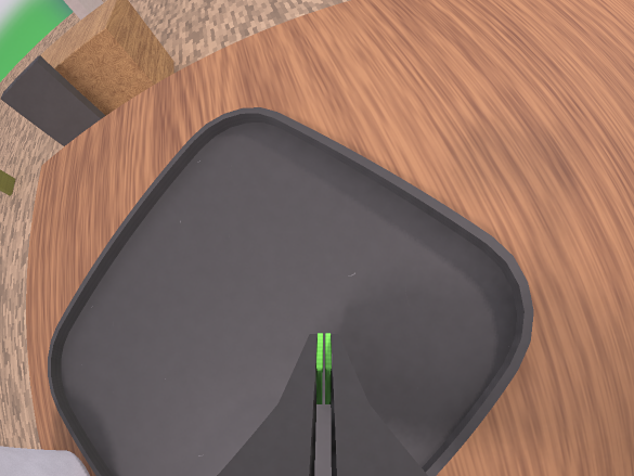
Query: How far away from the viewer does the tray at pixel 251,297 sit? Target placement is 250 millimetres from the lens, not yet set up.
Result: 163 millimetres
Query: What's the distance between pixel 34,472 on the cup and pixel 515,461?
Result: 262 millimetres
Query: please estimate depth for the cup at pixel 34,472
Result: 109 millimetres
